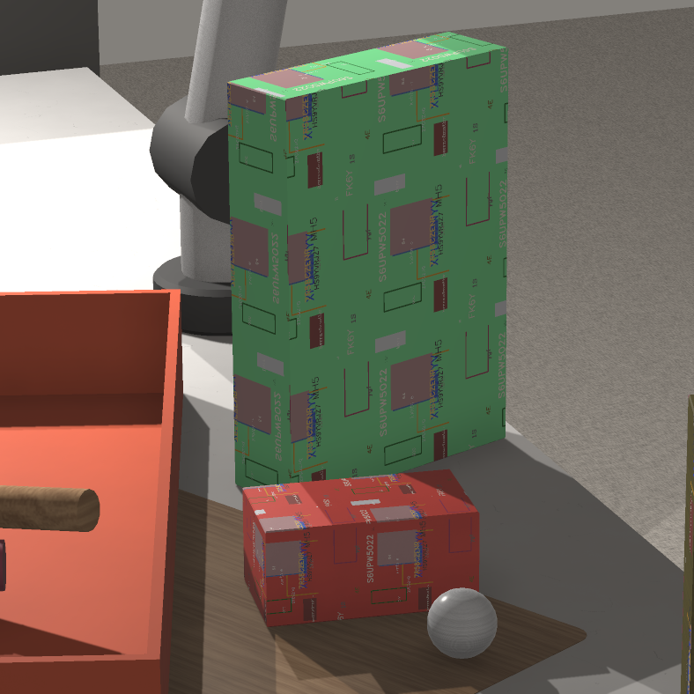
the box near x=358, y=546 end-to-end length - 0.14 m
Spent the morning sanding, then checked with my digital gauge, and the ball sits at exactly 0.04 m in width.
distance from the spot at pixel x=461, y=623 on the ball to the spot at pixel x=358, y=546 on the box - 0.1 m
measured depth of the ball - 2.01 m
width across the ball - 0.04 m
